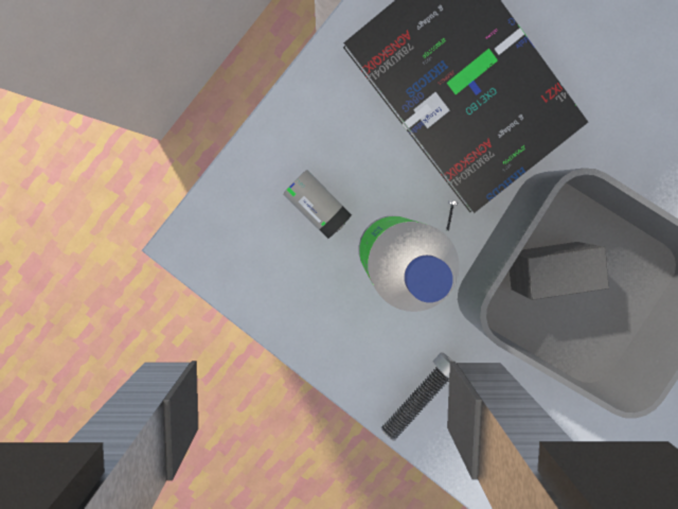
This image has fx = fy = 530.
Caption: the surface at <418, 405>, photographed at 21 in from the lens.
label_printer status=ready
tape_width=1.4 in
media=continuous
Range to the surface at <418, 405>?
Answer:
The depth is 21 in.
